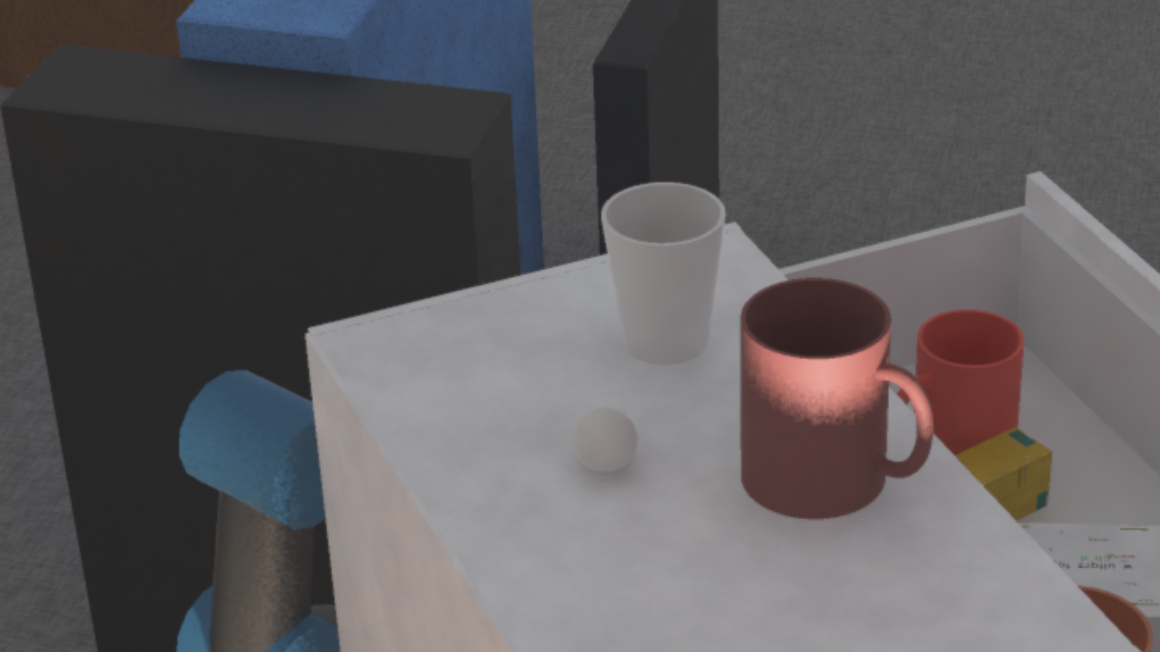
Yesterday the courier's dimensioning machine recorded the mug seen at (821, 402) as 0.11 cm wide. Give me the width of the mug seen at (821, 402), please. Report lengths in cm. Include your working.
0.11 cm can't be right, so I'll go by the picture.
Distance ≈ 157.2 cm
Edges: (741, 398), (927, 398)
Size in pixels = 927 - 741 = 186 px
Focal length ≈ 2690 px
Actual size = distance × size in pixels / focal length = 157.2 × 186 / 2690 = 10.9 cm
